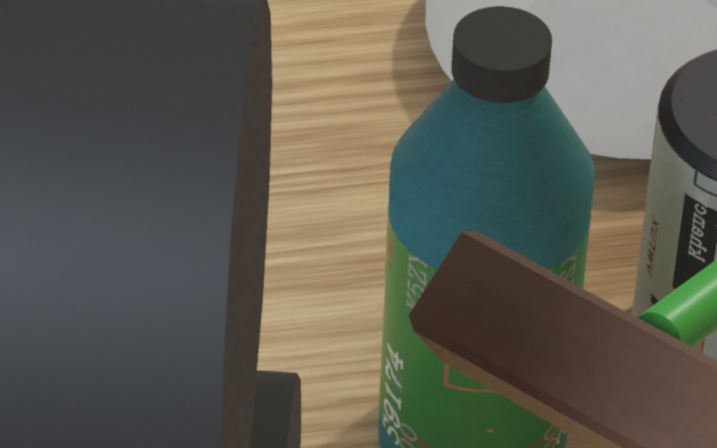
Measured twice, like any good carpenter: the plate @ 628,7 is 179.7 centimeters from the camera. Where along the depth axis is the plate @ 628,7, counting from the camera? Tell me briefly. Depth: 179.7 centimeters.
